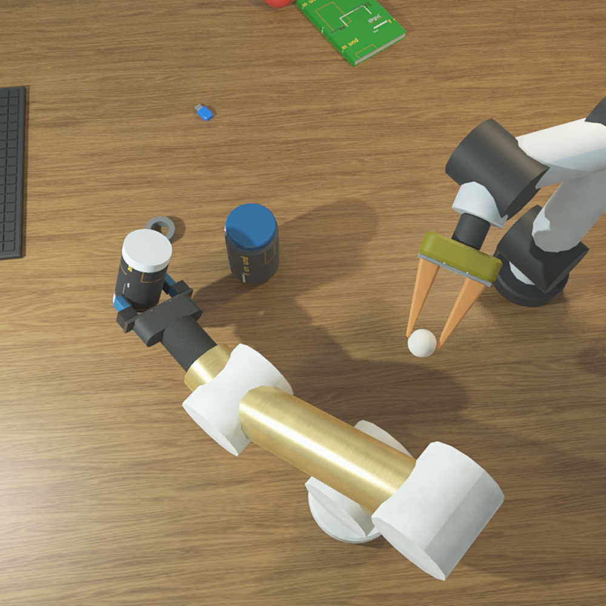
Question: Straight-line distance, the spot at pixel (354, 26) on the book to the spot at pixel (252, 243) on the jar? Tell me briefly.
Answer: approx 58.6 centimetres

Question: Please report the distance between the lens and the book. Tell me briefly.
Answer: About 153.9 centimetres.

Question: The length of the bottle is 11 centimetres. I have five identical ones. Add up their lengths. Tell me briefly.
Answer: It works out to 55 centimetres.

